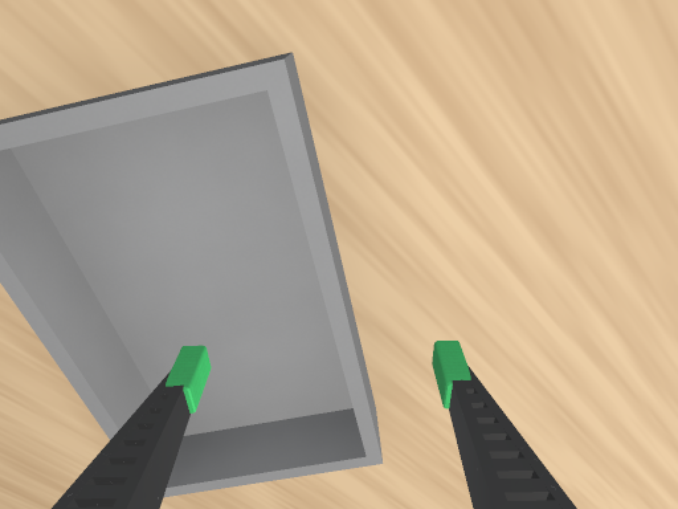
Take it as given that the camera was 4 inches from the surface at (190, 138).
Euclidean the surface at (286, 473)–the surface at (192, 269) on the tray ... 2.7 inches
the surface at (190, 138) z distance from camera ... 4 inches
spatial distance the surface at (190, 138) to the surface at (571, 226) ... 4.1 inches
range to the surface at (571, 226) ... 4.6 inches
